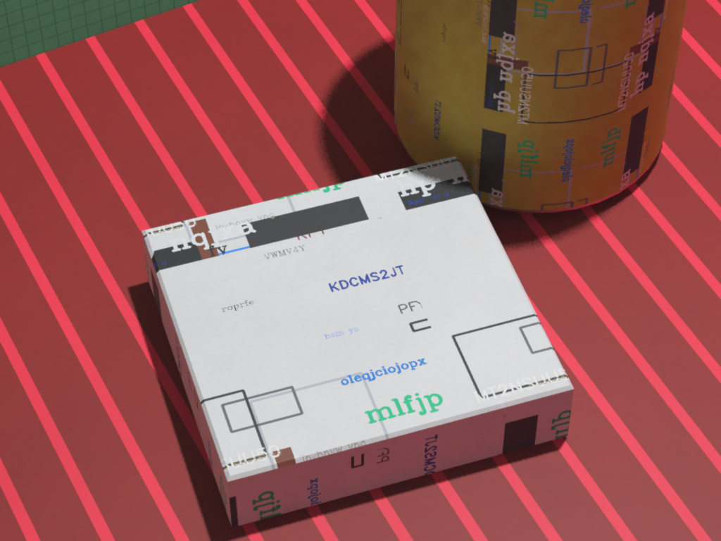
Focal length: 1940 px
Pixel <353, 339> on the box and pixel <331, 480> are 1.4 inches apart.
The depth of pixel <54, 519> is 17.7 inches.
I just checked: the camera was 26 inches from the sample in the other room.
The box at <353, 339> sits 18 inches from the camera.
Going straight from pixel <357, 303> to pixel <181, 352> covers 1.7 inches.
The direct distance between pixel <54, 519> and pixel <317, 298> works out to 3.2 inches.
